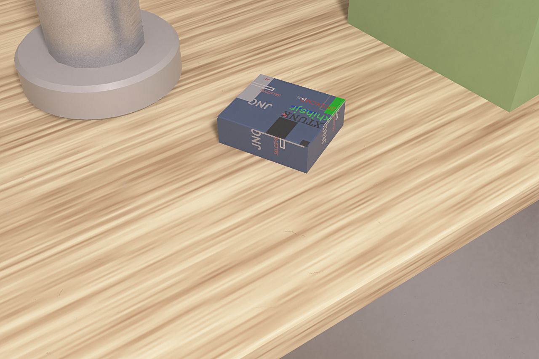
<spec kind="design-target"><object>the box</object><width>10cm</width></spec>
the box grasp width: 9cm.
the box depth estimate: 50cm.
